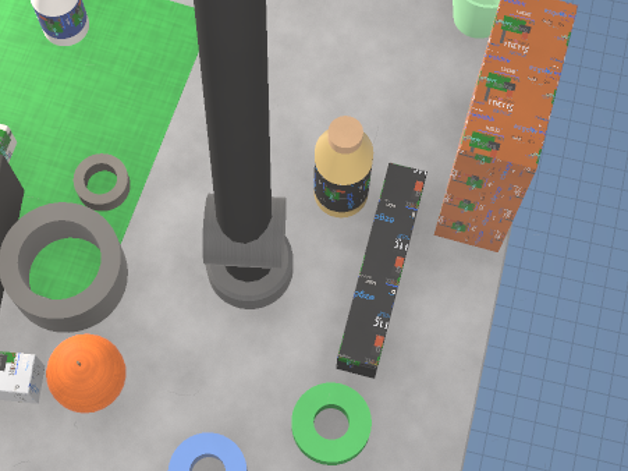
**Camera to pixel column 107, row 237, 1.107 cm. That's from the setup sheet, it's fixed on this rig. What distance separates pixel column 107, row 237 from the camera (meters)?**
About 1.107 m, going by the photo. Is 1.107 cm a typo?

